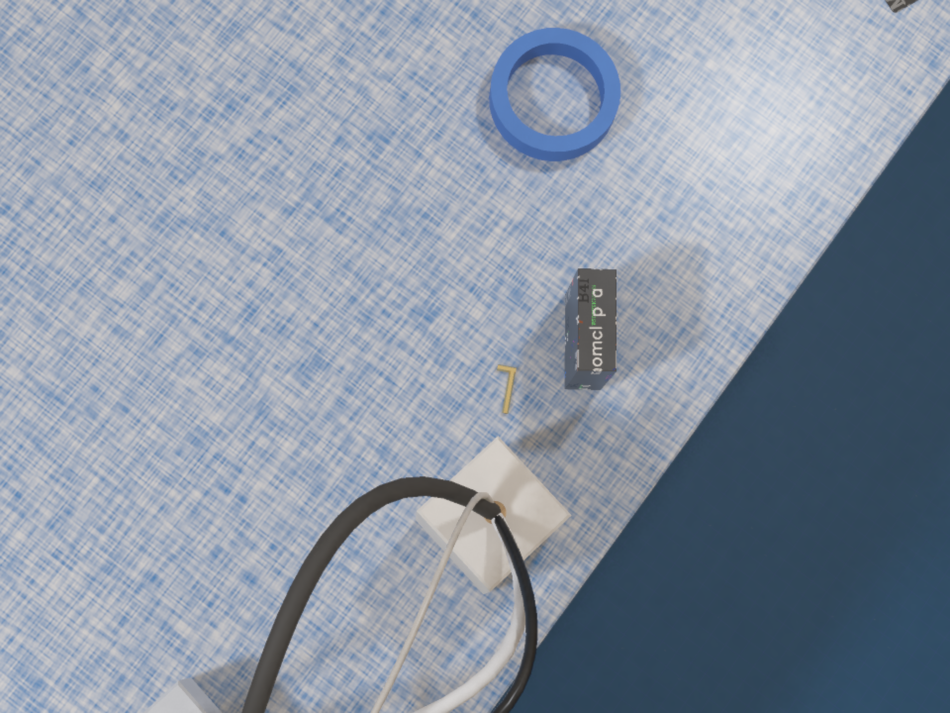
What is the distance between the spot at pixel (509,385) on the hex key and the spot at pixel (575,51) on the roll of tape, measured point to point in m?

About 0.27 meters apart.

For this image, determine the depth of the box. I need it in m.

I'd estimate 1.03 meters.

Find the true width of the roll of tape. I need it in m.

It measures about 0.099 meters.

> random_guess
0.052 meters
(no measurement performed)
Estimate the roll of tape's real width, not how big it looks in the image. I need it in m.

Around 0.099 meters, I'd say.

